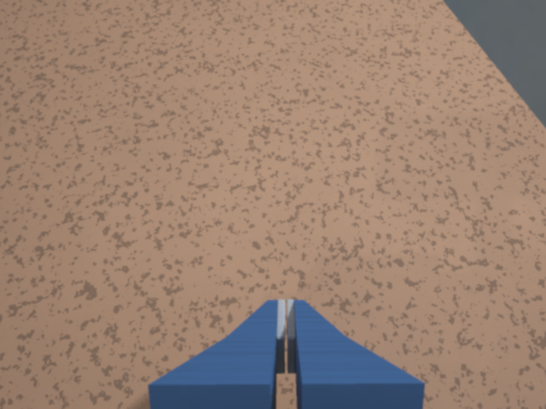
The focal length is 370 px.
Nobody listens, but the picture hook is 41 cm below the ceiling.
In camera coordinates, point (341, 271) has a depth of 16 cm.
